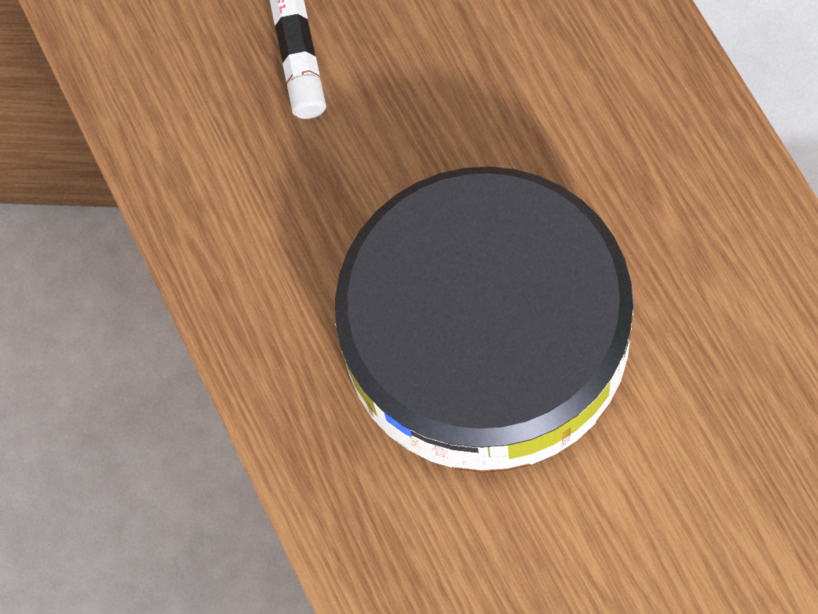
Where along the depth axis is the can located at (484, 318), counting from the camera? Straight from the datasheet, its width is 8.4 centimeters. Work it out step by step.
True size = 8.4 cm (as stated)
Edges: (335, 319), (632, 319)
Size in the image = 632 - 335 = 297 px
Focal length ≈ 1810 px
Distance = focal length × true size / size in the image = 1810 × 8.4 / 297 = 51.2 cm
